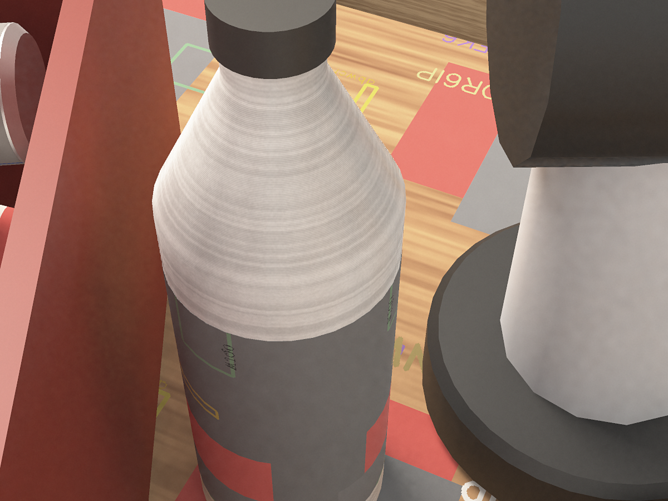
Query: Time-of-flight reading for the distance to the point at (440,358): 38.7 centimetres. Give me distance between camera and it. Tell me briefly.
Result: That's given as 38.7 centimetres.
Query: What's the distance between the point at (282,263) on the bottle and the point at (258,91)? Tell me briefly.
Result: I get 4.4 centimetres.
